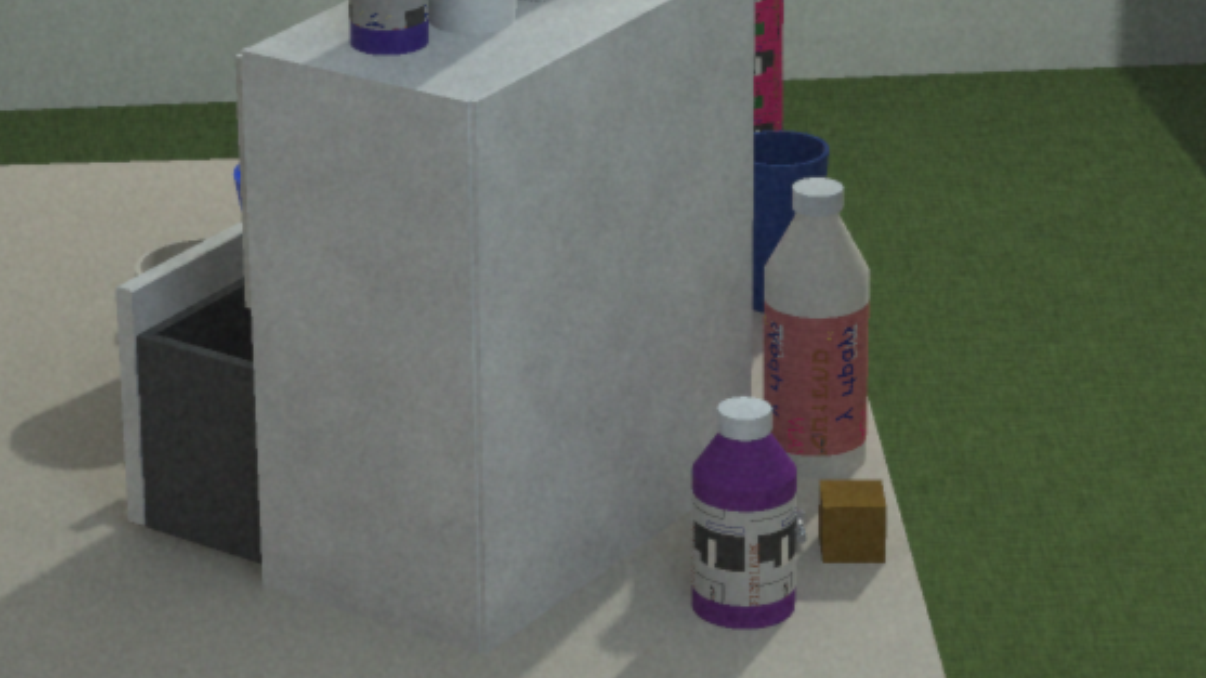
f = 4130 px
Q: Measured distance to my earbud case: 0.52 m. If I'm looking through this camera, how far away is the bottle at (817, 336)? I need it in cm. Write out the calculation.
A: Real span ≈ 6.1 cm
Opposite edges: (766, 327), (868, 329)
Span in pixels = √((868 - 766)² + (329 - 327)²) = 102 px
Distance = focal length × real span / span in pixels = 4130 × 6.1 / 102 = 247.0 cm
